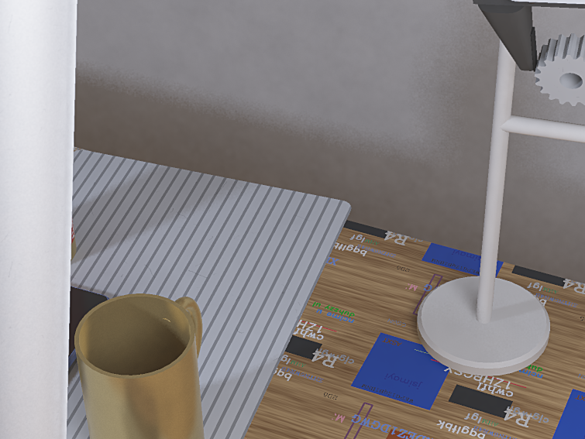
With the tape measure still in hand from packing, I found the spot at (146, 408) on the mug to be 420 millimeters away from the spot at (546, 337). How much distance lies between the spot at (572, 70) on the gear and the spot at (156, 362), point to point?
536 millimeters
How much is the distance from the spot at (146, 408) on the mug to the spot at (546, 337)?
420 millimeters
